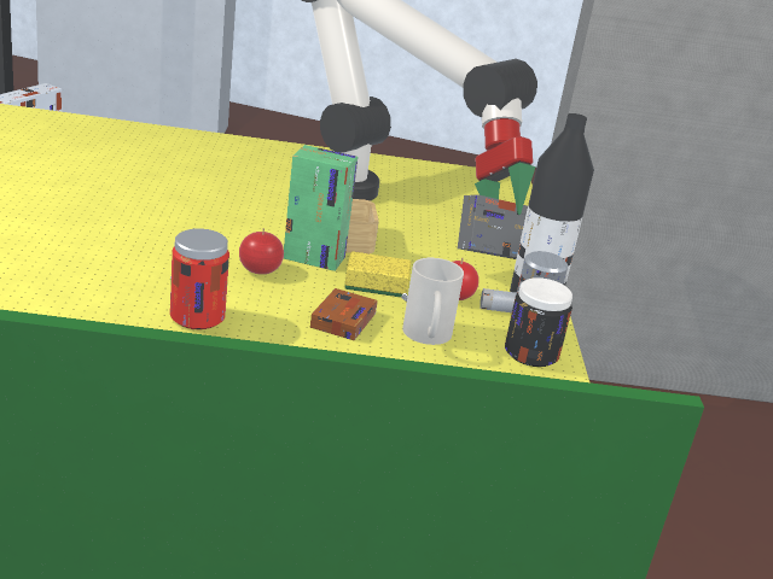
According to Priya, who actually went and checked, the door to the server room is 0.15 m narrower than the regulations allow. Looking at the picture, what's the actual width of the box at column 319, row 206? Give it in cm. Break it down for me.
Depth: about 161.2 cm
Opposite edges: (287, 203), (350, 211)
Span in the image = sqrt((350 - 287)^2 + (211 - 203)^2) = 64 px
Focal length: about 1000 px
True span = depth * span in the image / focal length = 161.2 * 64 / 1000 = 10.3 cm
